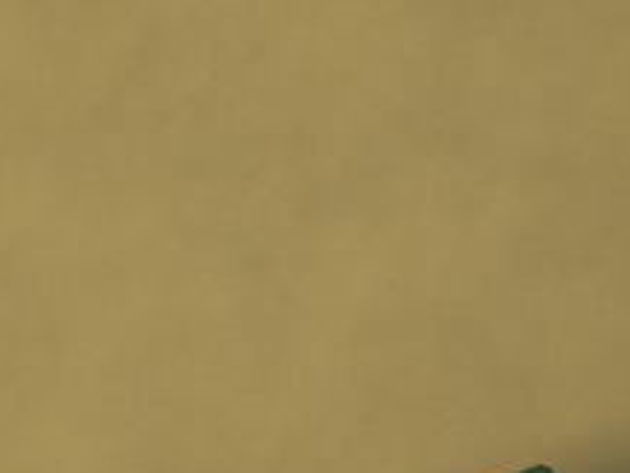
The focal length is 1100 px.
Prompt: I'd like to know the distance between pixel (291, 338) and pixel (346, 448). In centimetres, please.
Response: Approx. 3.9 cm

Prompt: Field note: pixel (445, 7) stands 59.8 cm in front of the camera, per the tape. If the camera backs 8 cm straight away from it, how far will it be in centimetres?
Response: 67.8 cm

